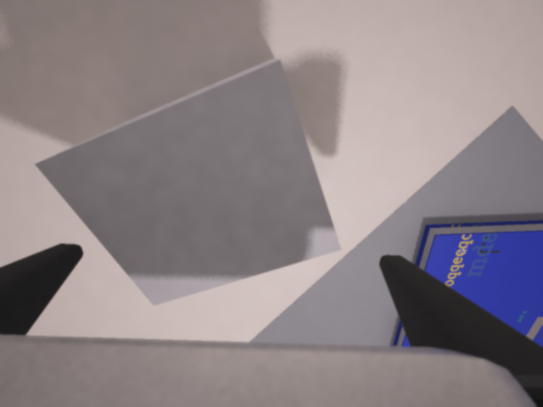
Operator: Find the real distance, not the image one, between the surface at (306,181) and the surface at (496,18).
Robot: About 9.2 cm apart.
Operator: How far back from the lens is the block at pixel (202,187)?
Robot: Roughly 7 cm.
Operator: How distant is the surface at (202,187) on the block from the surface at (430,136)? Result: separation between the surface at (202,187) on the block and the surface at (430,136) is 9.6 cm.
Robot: 9.6 cm, as you mentioned.
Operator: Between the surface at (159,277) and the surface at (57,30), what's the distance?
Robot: 9.1 cm
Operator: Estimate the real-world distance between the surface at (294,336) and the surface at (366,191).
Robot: I get 10.4 cm.
